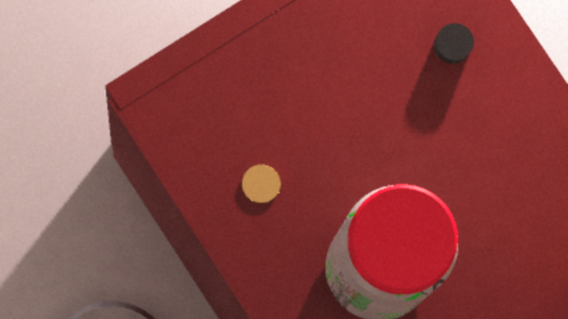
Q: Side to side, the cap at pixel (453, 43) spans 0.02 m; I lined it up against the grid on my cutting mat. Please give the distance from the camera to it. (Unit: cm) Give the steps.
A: Physical size = 2.0 cm (from the question)
Opposite edges: (434, 43), (473, 43)
Size in pixels = 473 - 434 = 39 px
Focal length ~ 2280 px
Depth = focal length * physical size / size in pixels = 2280 * 2.0 / 39 = 116.9 cm
